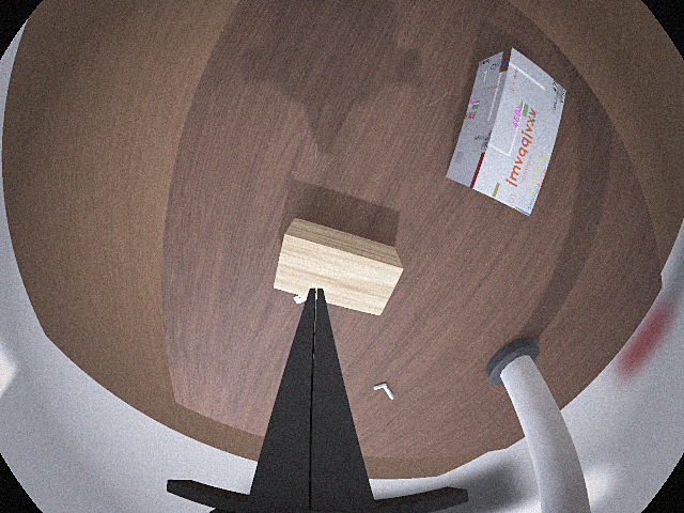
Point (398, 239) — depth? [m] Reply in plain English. The depth is 0.207m.
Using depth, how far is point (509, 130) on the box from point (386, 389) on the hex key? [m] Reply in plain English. 0.323m or so.
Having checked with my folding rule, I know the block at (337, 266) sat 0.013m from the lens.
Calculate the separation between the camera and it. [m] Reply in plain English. About 0.176m, going by the photo. Is 0.013m a typo?
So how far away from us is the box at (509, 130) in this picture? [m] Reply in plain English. Depth: 0.118m.
